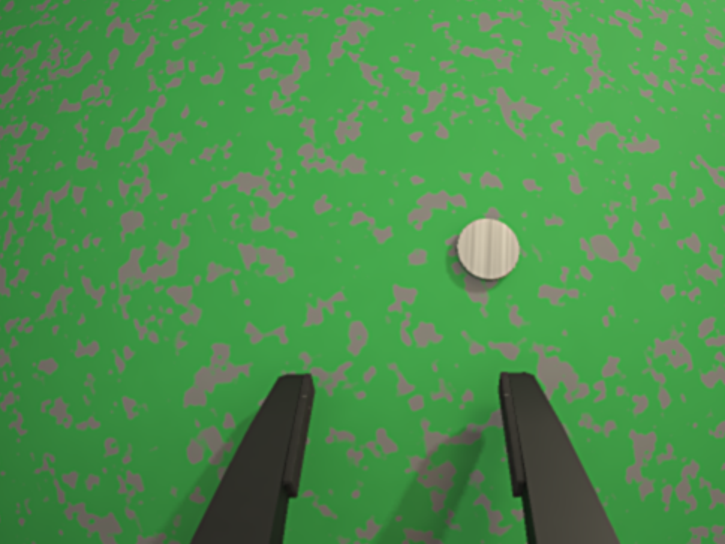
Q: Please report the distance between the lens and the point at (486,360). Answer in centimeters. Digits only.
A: 14.6
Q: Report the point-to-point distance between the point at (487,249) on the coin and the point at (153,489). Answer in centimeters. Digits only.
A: 12.2
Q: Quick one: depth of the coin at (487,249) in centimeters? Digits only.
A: 15.2
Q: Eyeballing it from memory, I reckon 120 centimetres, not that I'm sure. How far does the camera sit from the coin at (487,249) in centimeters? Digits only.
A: 15.2
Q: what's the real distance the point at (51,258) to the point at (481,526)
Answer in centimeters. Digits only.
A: 15.9
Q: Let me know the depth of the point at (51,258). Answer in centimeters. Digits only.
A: 15.8
